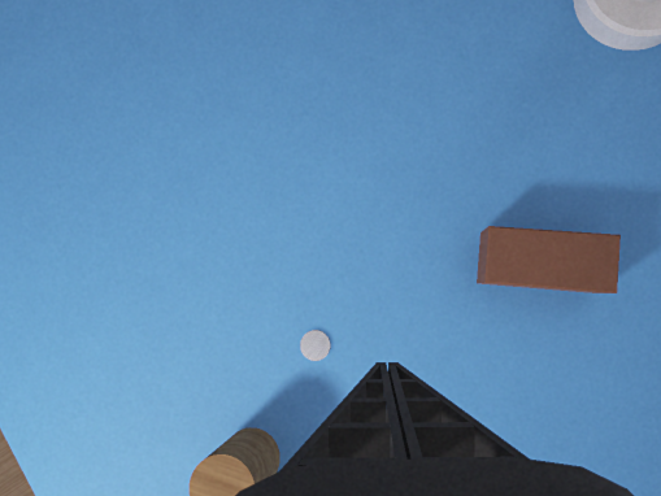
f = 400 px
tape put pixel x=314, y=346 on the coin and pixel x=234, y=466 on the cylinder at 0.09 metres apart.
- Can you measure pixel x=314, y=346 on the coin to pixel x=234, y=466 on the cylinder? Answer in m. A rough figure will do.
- 0.09 metres
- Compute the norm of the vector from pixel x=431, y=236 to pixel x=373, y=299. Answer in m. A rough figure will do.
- roughly 0.06 metres
